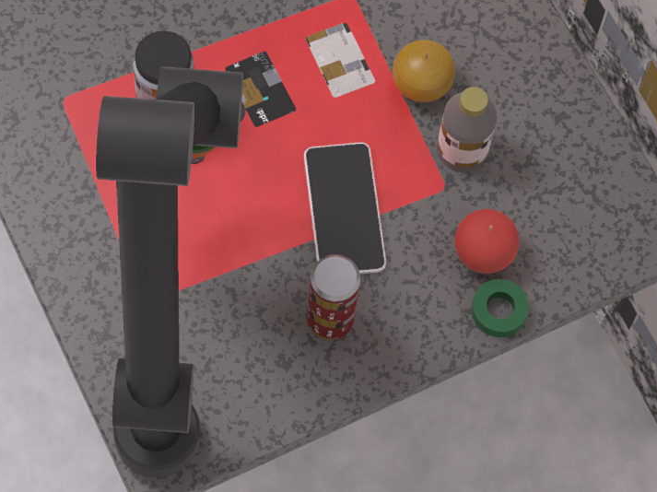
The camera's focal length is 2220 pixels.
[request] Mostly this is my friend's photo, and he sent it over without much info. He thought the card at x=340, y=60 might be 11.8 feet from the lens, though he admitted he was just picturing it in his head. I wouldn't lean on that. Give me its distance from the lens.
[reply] 8.6 feet
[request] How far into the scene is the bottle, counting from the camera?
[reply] 8.1 feet
